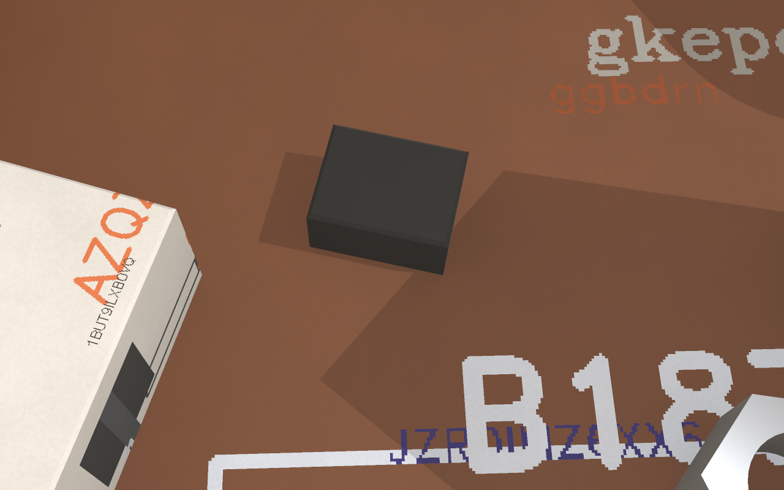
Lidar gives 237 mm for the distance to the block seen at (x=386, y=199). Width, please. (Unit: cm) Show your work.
Depth = 23.7 cm (given)
Edges: (316, 183), (455, 213)
Apparent size = √((455 − 316)² + (213 − 183)²) = 142 px
Focal length ≈ 950 px
Actual size = depth × apparent size ÷ focal length = 23.7 × 142 ÷ 950 = 3.5 cm
